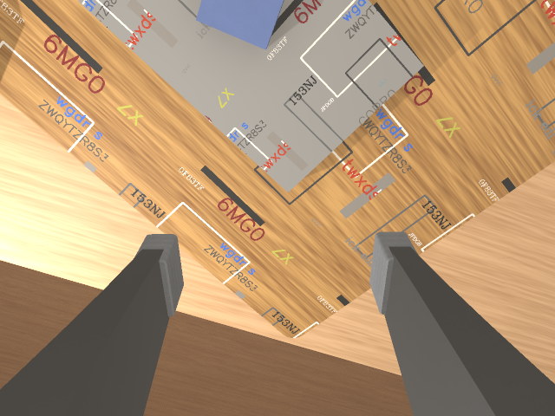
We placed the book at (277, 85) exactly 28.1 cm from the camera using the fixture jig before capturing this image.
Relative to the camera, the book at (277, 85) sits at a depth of 28.1 cm.
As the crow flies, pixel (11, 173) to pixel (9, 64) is 8.8 cm.
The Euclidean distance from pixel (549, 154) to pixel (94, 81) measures 35 cm.
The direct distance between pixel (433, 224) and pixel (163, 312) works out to 29.4 cm.
